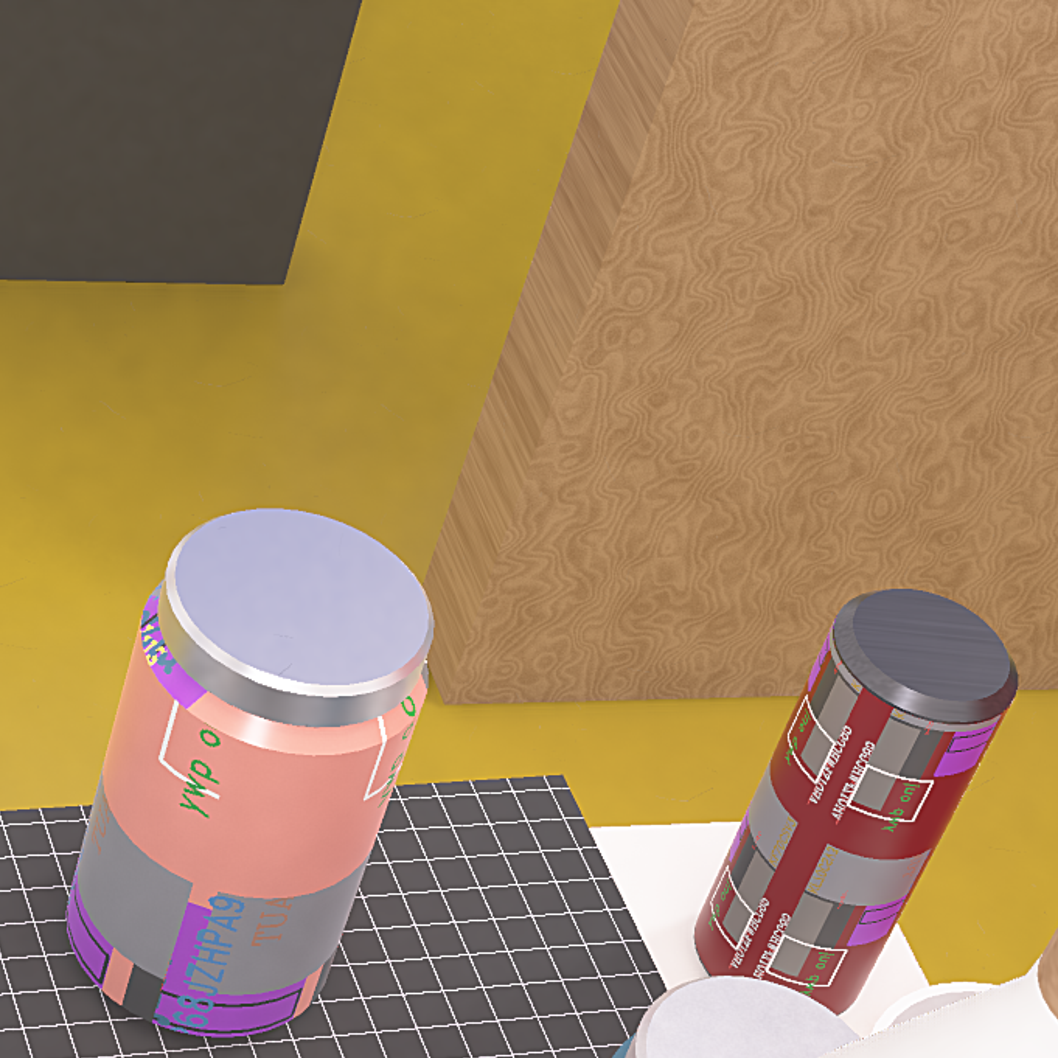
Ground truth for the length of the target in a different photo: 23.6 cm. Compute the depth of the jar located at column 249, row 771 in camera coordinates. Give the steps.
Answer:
Real size ≈ 15.0 cm
Edge pixels: (160, 1023), (329, 518)
Size in pixels = √((329 - 160)² + (1023 - 518)²) = 533 px
Focal length ≈ 3190 px
Depth = focal length · real size / size in pixels = 3190 · 15.0 / 533 = 89.8 cm
